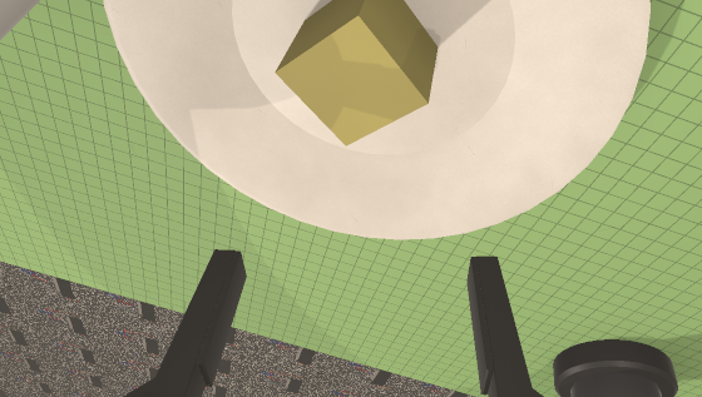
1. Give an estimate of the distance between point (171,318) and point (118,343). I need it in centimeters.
About 45.8 centimeters apart.
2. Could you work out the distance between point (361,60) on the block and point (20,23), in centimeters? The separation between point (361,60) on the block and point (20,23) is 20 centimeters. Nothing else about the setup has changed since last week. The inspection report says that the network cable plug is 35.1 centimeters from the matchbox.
Straight line: 20 centimeters.
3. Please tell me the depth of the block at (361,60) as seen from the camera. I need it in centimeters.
19.4 centimeters.
